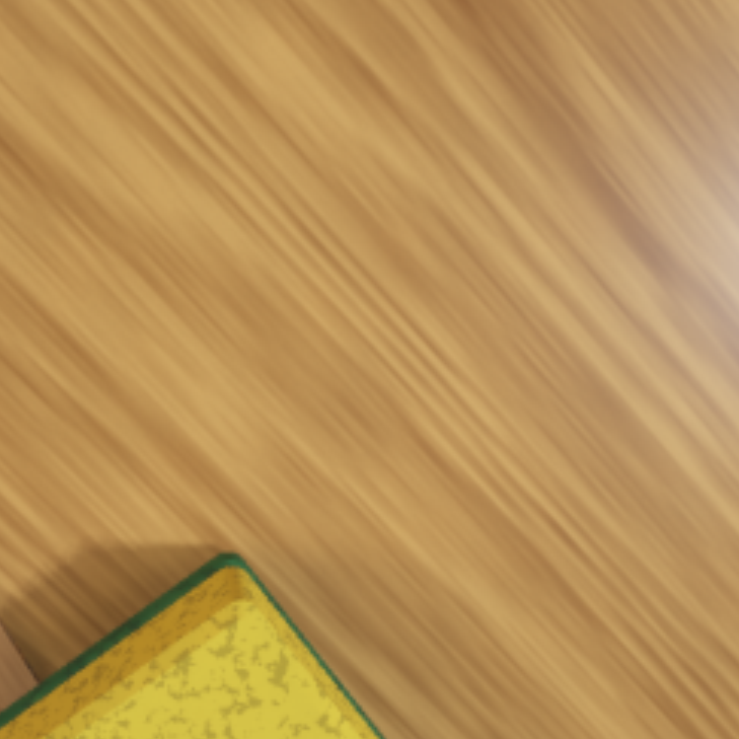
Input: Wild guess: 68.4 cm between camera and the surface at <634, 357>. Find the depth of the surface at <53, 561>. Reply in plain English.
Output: Close to 20.5 cm.
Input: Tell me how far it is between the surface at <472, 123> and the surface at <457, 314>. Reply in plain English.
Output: Roughly 2.9 cm in a straight line.
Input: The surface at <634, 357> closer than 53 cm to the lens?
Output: Yes.
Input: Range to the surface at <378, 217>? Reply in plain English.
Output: The camera is 20.4 cm from the surface at <378, 217>.
